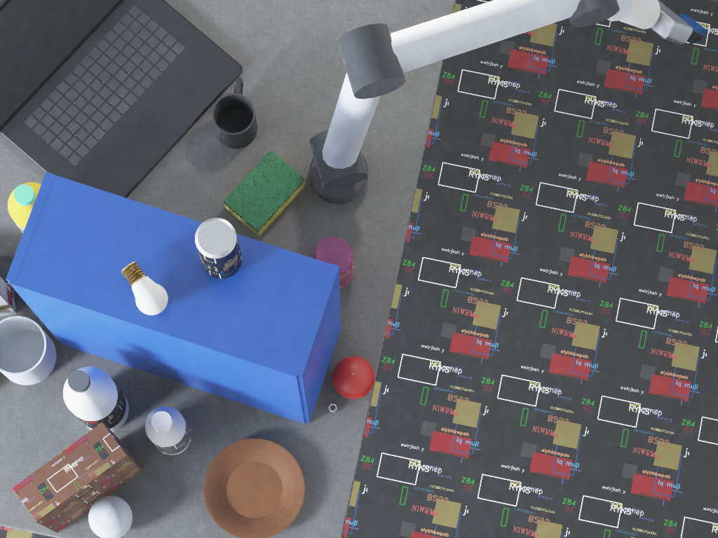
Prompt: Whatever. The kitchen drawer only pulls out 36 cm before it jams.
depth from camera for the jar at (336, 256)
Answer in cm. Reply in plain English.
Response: In camera coordinates, the jar at (336, 256) has a depth of 296 cm.

